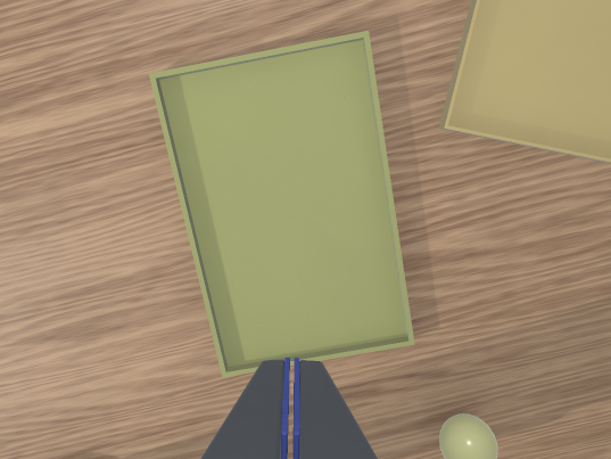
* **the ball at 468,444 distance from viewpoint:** 299 mm
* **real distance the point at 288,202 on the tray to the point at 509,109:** 159 mm
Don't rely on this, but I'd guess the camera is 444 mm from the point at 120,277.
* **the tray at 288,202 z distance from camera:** 294 mm
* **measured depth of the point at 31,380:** 325 mm
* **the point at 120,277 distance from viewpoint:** 308 mm
